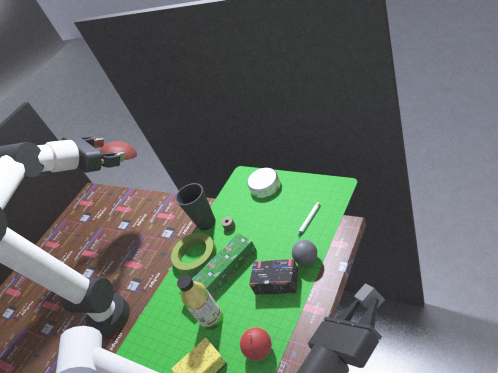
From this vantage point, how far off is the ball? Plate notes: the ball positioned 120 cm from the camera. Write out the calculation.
Depth = 120.0 cm (your figure)
There's nothing to calculate: the depth is 120.0 cm.
